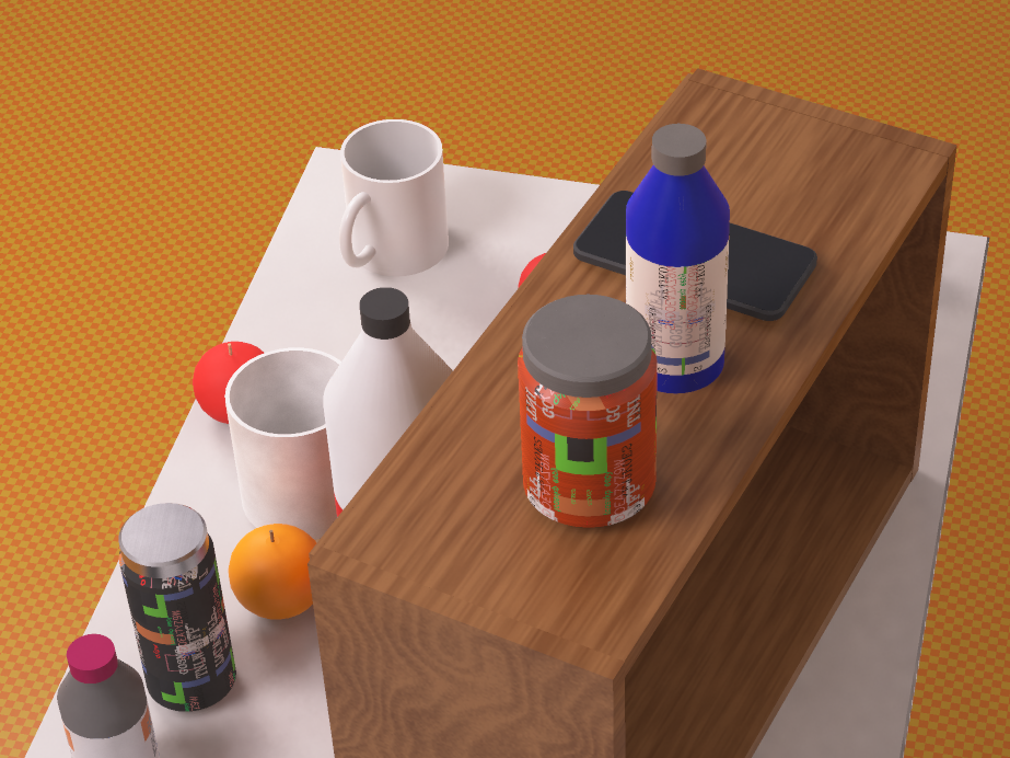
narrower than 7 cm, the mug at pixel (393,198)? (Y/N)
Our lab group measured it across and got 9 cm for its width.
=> N
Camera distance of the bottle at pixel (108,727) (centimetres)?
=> 180
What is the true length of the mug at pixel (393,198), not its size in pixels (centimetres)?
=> 14
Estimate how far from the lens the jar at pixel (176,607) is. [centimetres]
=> 184
